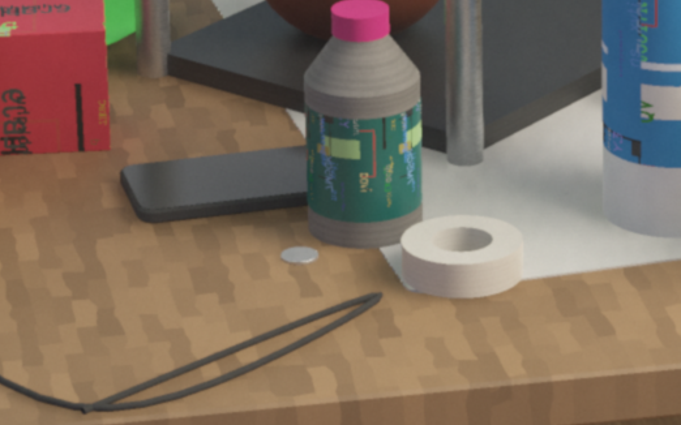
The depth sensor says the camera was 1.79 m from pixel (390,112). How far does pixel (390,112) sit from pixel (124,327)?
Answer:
The distance from pixel (124,327) to pixel (390,112) is 0.15 m.
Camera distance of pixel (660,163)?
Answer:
The depth of pixel (660,163) is 1.8 m.
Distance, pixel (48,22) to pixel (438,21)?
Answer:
Measured in 3D, the distance from pixel (48,22) to pixel (438,21) is 0.22 m.
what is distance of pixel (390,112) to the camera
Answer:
The distance from the camera to pixel (390,112) is 1.79 m.
